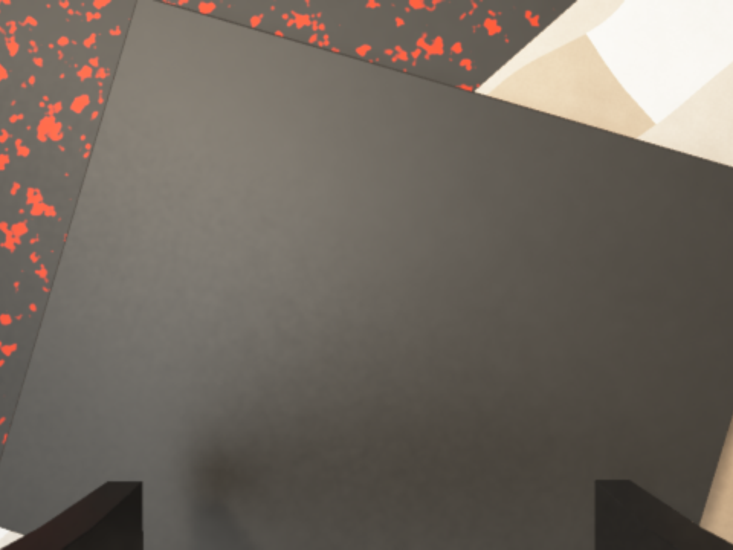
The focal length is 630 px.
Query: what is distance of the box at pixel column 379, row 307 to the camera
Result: 16.2 cm
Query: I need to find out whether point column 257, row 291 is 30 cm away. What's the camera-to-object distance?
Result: 16.3 cm
